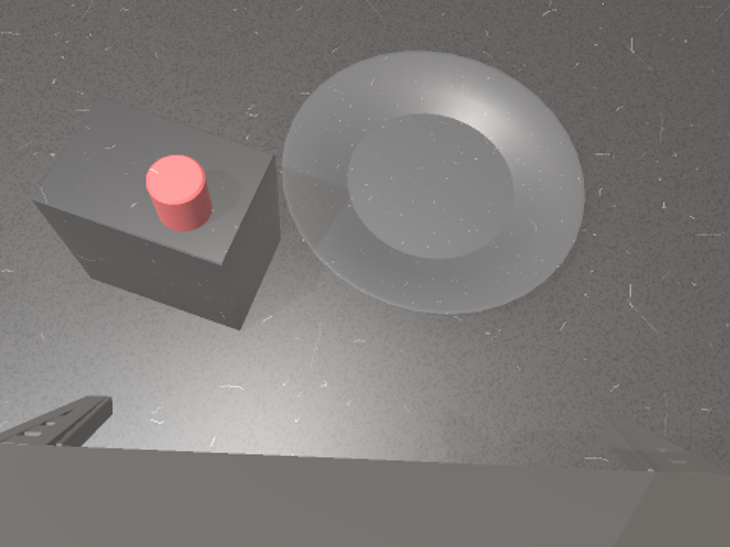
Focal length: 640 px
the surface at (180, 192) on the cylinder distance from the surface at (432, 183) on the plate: 20.1 centimetres.
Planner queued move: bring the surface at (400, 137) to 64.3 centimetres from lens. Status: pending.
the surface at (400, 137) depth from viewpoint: 44.5 centimetres.
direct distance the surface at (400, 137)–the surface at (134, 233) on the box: 21.1 centimetres.
